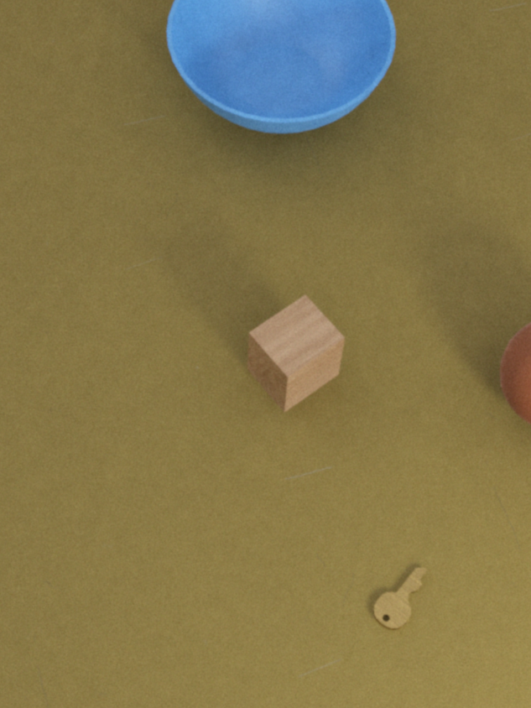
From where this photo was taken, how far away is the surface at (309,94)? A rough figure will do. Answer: 86 centimetres
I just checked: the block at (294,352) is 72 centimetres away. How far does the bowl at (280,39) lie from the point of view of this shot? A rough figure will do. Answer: 88 centimetres
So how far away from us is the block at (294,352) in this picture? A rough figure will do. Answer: 72 centimetres
